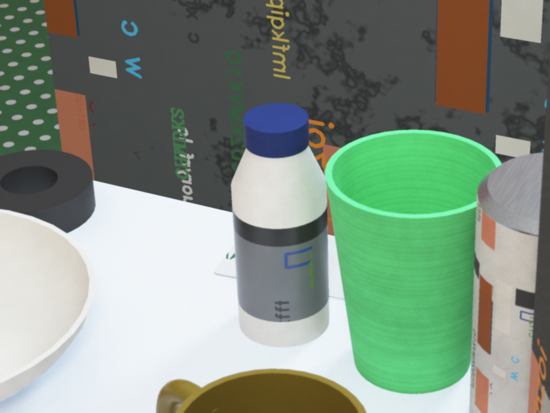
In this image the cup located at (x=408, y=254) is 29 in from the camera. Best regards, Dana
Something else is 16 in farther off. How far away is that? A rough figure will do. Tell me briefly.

That would be 45 in.

